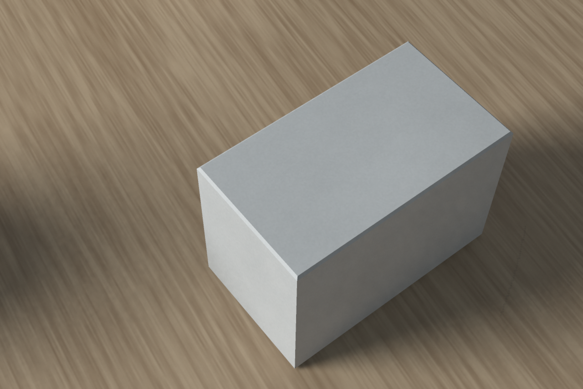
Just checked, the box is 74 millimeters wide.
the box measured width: 74 millimeters
